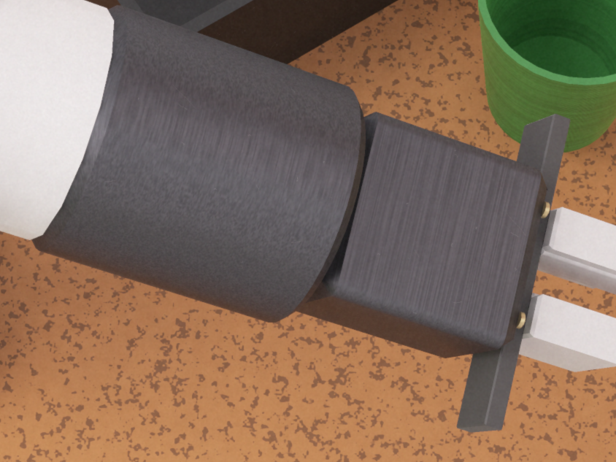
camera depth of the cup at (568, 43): 91.7 centimetres.
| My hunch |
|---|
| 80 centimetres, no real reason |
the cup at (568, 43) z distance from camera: 91.7 centimetres.
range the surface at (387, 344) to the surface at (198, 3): 17.7 centimetres.
